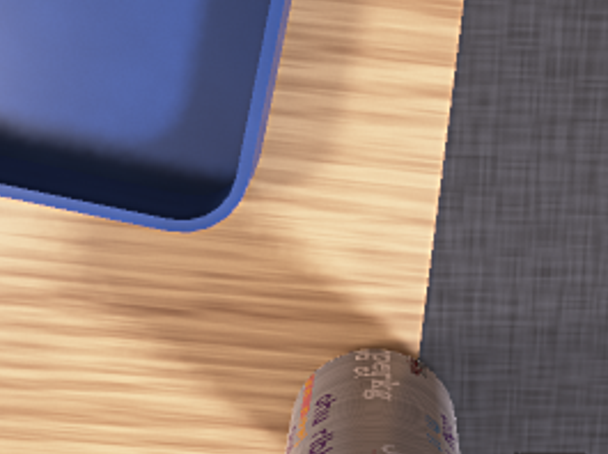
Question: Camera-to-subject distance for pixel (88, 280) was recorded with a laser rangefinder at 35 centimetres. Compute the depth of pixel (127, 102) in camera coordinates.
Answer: 33 centimetres

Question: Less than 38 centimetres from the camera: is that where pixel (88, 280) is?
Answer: yes

